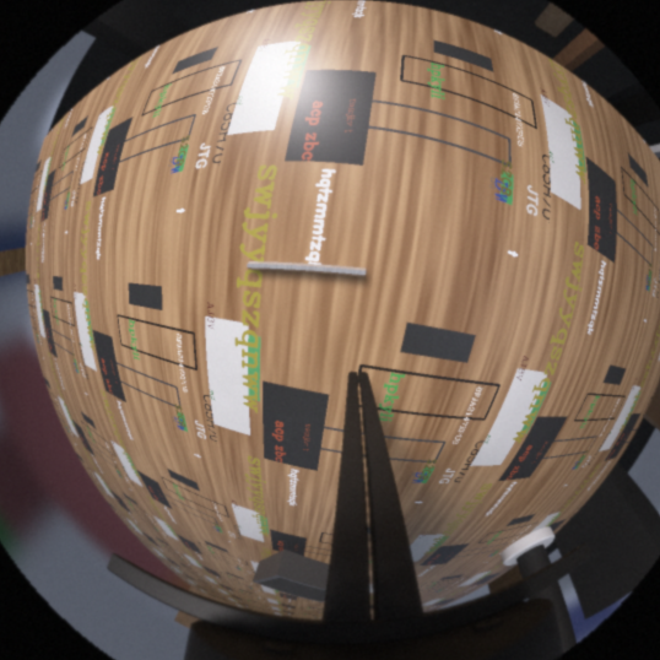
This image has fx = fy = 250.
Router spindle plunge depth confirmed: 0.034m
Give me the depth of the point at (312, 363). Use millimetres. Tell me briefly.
Approximately 137 mm.
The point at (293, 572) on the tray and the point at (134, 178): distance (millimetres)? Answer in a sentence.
I'd say 424 mm.
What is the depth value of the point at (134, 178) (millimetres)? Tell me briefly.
118 mm, roughly.
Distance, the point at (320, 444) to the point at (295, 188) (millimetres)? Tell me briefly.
Approximately 156 mm.
